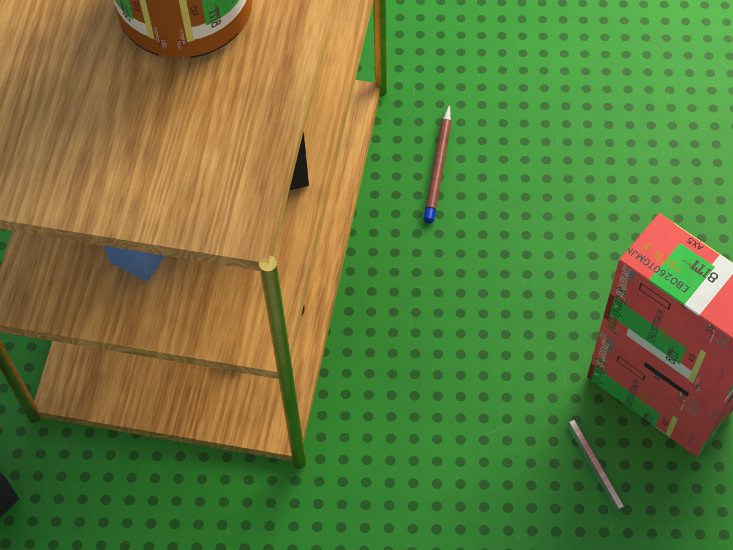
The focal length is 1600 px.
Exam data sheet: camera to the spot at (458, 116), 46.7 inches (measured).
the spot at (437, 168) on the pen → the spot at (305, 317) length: 6 inches
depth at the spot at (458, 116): 46.7 inches
